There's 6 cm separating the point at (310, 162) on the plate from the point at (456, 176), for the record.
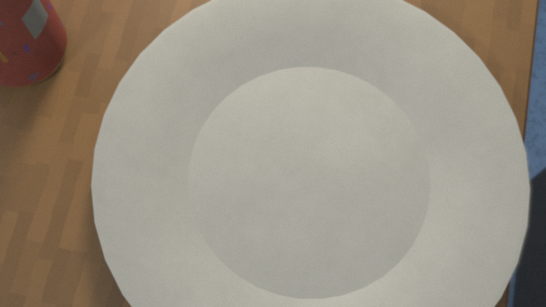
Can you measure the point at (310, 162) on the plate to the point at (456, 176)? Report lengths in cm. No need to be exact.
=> 6 cm
